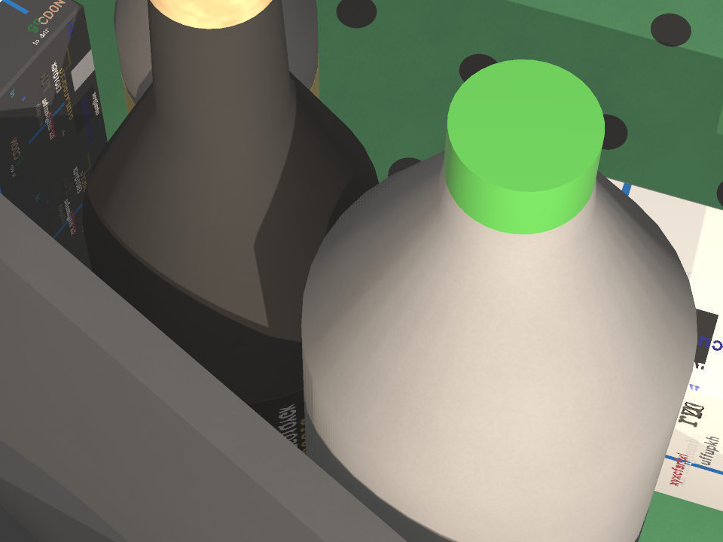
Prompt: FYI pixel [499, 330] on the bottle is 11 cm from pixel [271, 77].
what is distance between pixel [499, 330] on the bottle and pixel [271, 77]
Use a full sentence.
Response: Taking depth into account, pixel [499, 330] on the bottle and pixel [271, 77] are 11 cm apart.

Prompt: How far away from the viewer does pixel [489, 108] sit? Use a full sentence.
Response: Measured from the camera, pixel [489, 108] is 52.2 cm away.

